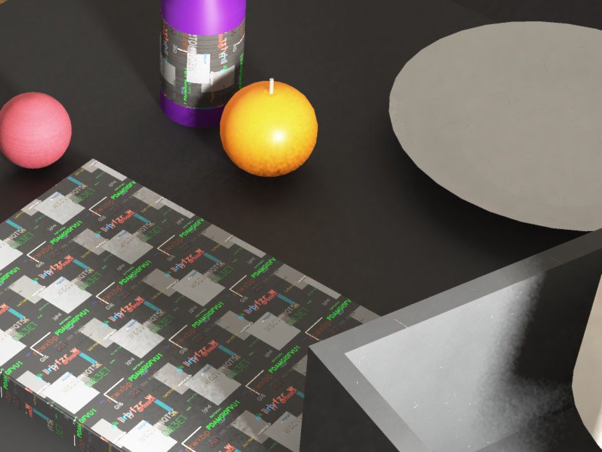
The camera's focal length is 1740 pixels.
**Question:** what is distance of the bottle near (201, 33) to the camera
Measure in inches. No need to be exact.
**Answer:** 43

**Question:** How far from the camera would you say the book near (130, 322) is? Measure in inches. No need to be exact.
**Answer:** 38

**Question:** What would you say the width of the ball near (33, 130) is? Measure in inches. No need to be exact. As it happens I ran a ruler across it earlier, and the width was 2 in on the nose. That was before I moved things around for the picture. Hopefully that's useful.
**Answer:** 2

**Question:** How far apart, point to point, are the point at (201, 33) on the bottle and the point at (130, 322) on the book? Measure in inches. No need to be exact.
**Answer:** 9

